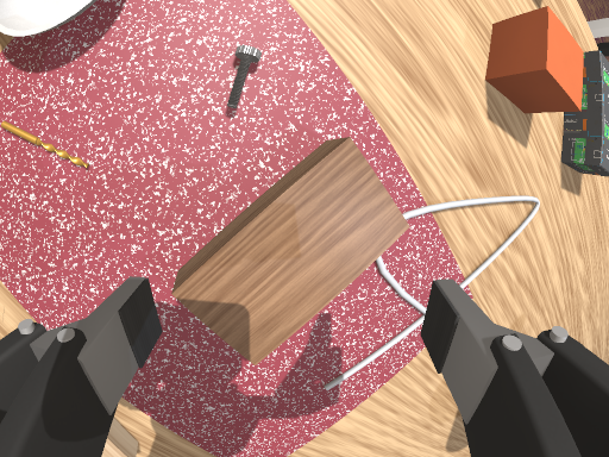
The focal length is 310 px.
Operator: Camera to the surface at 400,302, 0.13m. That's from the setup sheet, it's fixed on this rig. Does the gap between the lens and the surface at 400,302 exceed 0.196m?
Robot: No.
